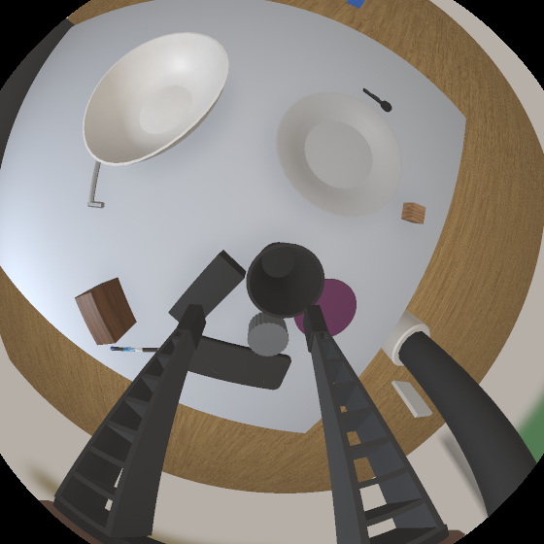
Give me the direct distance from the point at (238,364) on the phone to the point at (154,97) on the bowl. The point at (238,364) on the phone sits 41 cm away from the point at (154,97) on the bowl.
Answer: The stated value is 41 cm.
